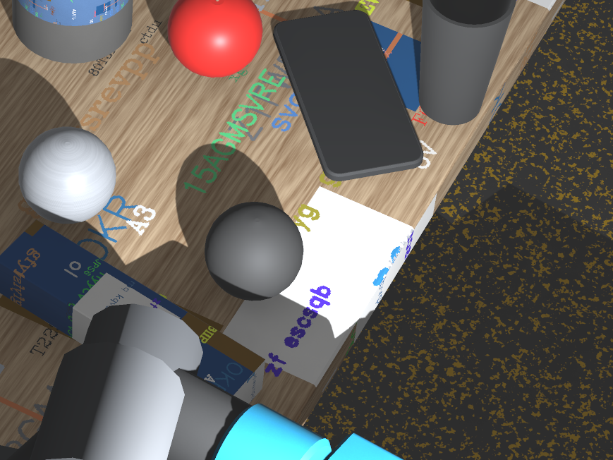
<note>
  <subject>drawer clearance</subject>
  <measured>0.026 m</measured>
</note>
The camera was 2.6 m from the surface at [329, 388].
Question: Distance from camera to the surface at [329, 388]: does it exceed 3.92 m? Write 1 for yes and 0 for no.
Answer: 0

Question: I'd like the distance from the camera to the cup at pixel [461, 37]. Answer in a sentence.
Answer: The range from the camera to the cup at pixel [461, 37] is 1.82 m.

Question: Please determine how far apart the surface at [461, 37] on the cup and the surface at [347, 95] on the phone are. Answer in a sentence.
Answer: Measured in 3D, the distance from the surface at [461, 37] on the cup to the surface at [347, 95] on the phone is 0.12 m.

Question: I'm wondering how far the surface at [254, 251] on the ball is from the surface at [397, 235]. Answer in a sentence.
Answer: Going straight from the surface at [254, 251] on the ball to the surface at [397, 235] covers 0.14 m.

